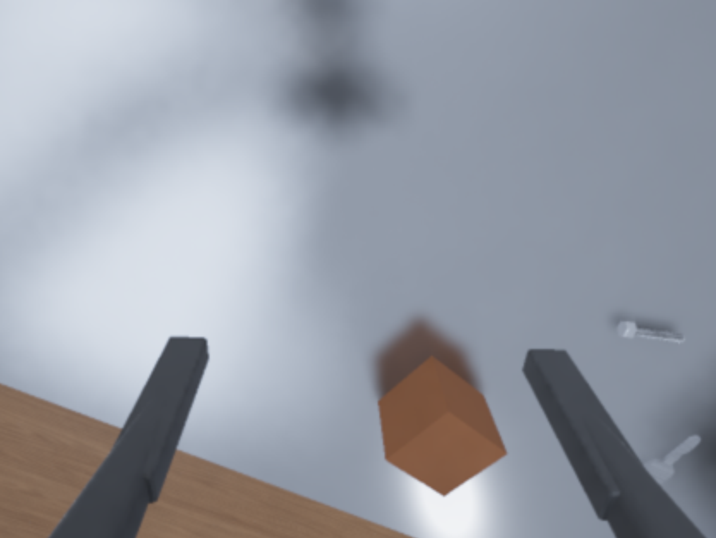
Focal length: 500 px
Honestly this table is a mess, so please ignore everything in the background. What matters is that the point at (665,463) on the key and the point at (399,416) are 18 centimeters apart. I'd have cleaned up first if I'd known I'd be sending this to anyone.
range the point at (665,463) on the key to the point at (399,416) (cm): 18
